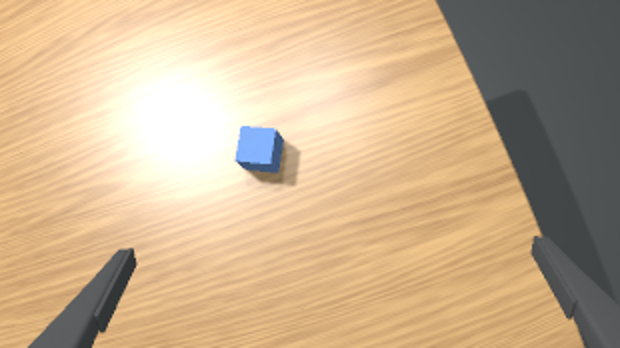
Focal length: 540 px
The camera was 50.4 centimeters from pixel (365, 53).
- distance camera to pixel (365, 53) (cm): 50.4
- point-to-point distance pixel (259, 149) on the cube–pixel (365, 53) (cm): 13.9
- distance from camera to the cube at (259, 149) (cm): 46.5
